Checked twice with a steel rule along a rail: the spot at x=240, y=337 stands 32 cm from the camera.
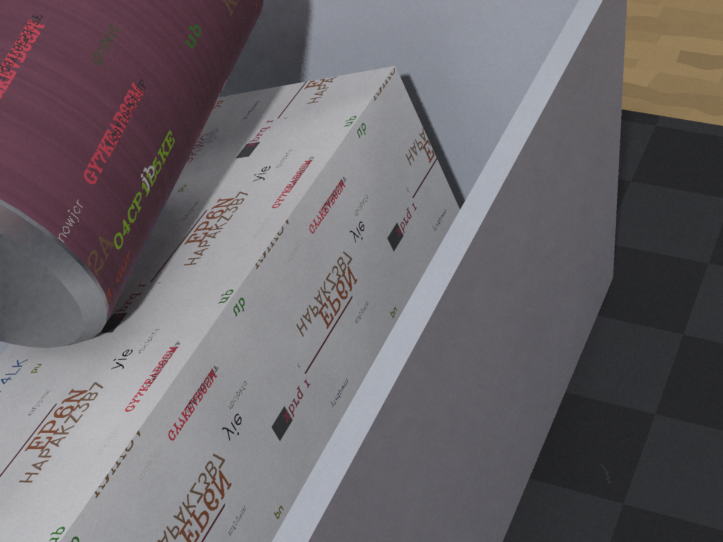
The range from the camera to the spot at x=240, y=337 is 32 cm.
